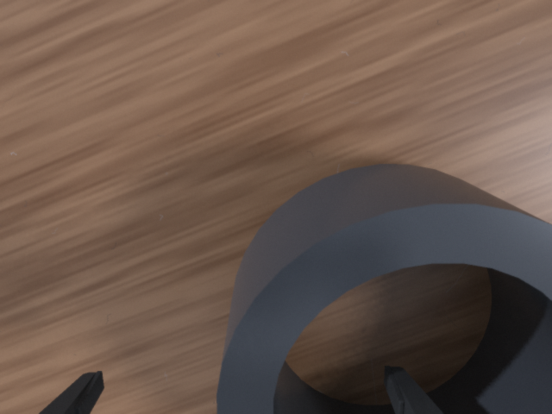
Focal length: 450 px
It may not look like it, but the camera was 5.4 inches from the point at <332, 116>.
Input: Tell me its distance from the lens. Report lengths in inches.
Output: 5.4
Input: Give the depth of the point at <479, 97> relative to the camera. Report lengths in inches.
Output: 5.4
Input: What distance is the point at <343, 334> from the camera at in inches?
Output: 6.2
